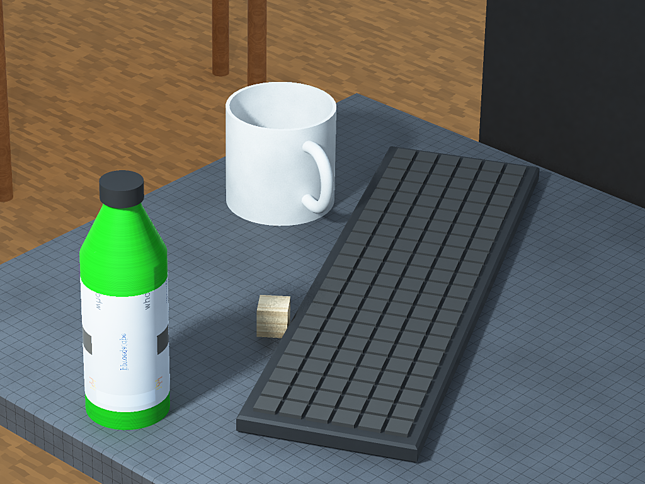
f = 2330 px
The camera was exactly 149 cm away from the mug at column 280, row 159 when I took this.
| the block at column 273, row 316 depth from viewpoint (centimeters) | 139 |
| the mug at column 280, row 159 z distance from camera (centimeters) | 149 |
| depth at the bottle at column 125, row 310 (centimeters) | 127 |
